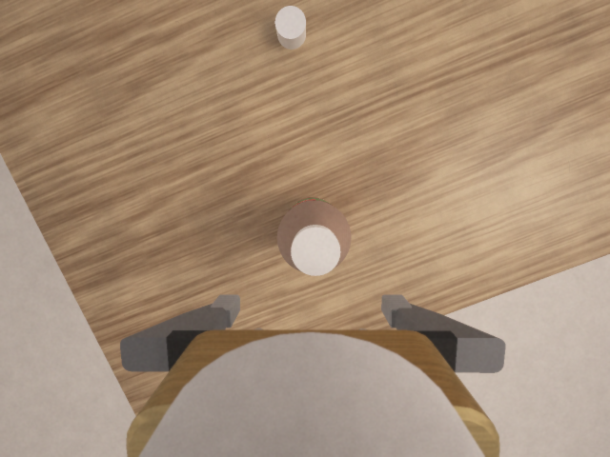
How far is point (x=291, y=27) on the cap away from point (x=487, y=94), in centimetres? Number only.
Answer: 22.1
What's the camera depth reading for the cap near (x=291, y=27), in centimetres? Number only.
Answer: 30.6
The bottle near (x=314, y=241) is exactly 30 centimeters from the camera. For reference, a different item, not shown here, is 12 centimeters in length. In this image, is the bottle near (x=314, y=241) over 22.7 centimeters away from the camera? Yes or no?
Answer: Yes.
